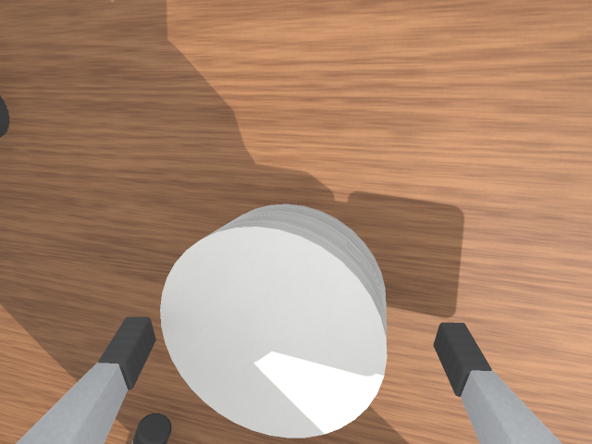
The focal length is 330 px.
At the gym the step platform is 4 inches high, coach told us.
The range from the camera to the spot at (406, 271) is 4 inches.
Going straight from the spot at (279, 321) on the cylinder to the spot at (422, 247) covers 2 inches.
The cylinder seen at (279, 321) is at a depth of 3 inches.
